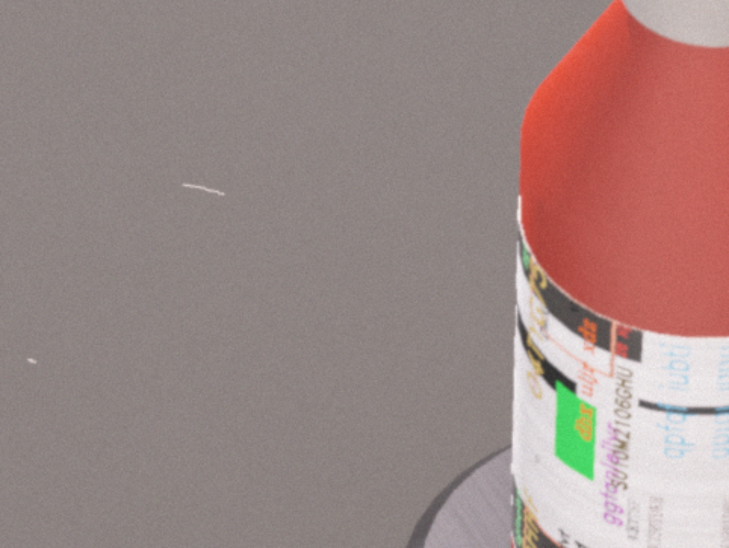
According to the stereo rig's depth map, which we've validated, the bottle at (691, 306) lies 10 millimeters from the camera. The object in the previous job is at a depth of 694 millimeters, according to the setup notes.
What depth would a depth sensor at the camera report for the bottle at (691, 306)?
It looks closer to 679 millimeters, so I'd double-check that 10 millimeters.
